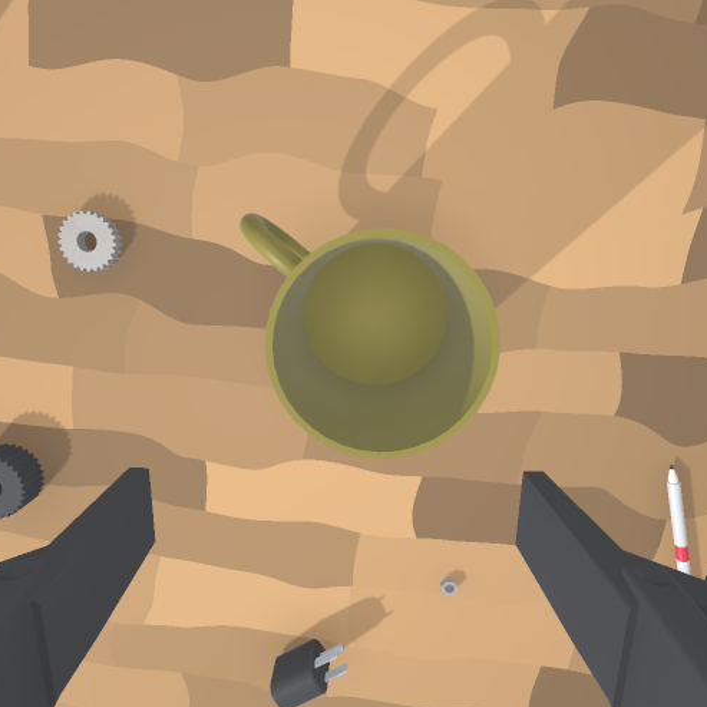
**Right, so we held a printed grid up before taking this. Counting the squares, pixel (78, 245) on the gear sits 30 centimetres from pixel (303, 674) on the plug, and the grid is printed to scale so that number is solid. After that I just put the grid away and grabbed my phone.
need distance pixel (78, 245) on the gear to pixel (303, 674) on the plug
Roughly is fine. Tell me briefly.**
From what you told me, 30 centimetres.

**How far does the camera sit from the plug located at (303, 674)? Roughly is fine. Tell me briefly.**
31 centimetres.

